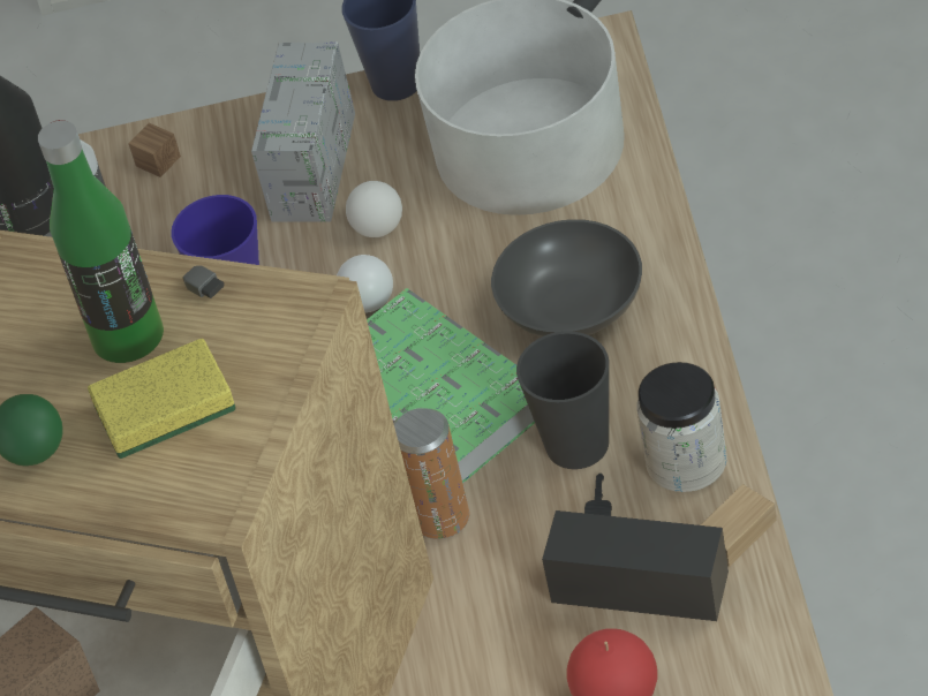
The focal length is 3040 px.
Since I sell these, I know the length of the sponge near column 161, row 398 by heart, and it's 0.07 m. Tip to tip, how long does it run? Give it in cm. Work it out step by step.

Real size ~ 7.0 cm (given)
Answer: 7.0 cm
